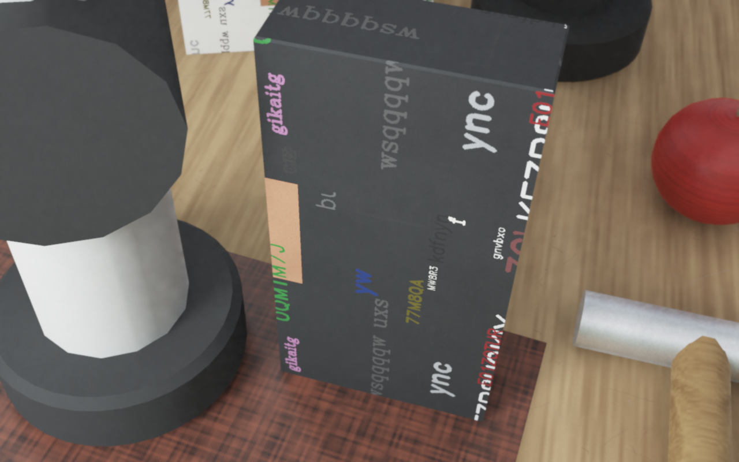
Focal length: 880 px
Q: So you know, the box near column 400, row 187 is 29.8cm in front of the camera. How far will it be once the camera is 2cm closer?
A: 27.8cm
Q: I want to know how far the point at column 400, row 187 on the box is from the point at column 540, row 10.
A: 29.5cm
